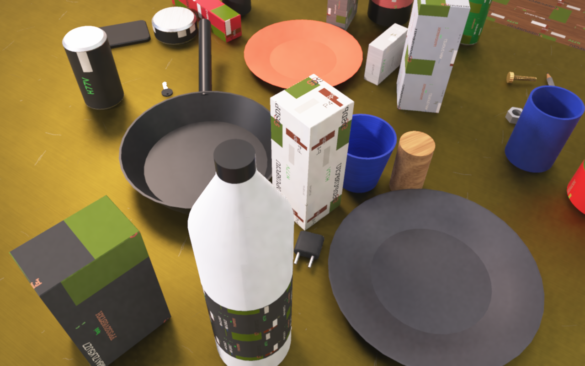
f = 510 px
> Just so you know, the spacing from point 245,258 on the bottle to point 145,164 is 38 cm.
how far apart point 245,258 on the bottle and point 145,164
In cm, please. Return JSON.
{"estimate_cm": 38}
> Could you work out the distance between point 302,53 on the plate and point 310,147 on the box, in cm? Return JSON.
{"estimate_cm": 38.4}
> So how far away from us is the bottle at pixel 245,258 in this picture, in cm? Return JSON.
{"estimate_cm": 34.8}
